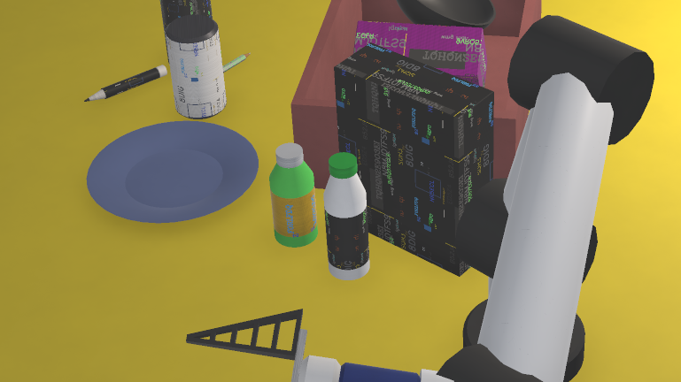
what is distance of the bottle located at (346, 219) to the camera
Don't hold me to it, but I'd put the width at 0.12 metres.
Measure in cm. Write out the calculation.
Real span: about 4.5 cm
Edge pixels: (325, 217), (367, 215)
Apparent span = sqrt((367 - 325)^2 + (217 - 215)^2) = 42 px
Focal length: about 1500 px
Depth = focal length * real span / apparent span = 1500 * 4.5 / 42 = 160.7 cm
